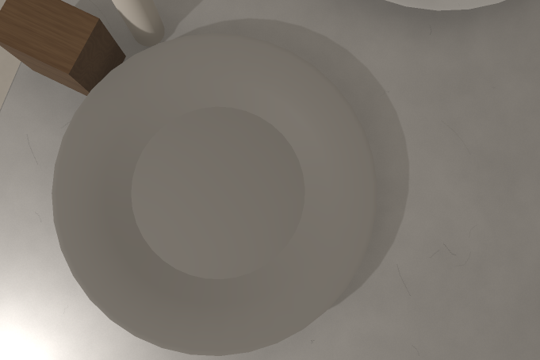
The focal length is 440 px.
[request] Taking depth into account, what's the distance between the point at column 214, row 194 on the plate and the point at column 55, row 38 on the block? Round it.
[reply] 5 inches
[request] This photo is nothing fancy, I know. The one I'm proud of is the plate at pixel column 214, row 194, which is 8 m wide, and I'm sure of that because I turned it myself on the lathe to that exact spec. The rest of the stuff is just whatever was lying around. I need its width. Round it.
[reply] About 8 inches, going by the photo. Is 8 m a typo?
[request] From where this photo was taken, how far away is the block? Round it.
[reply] 10 inches
